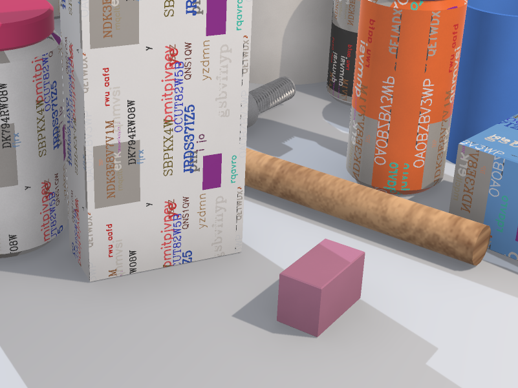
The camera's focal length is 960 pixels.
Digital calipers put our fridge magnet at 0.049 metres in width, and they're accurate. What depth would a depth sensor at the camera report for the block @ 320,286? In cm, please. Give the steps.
Actual size: about 5.8 cm
Edge pixels: (280, 321), (359, 250)
Apparent size = sqrt((359 - 280)^2 + (321 - 250)^2) = 106 px
Depth = focal length * actual size / apparent size = 960 * 5.8 / 106 = 52.5 cm
